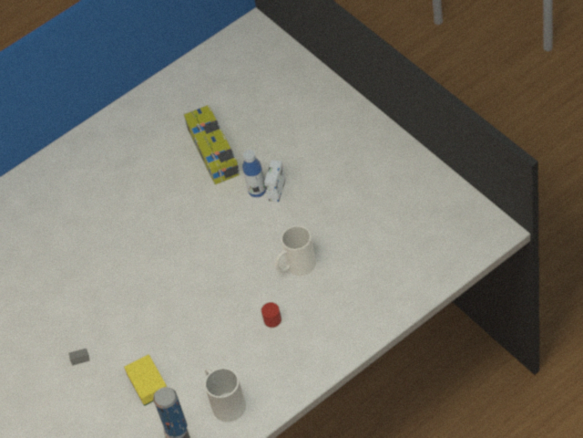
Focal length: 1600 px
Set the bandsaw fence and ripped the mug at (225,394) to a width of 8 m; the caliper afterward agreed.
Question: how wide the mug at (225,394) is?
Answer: Roughly 8 centimetres. The 8 m figure must have the wrong number or unit.

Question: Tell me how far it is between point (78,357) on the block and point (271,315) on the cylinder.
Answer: Around 47 centimetres, point to point.

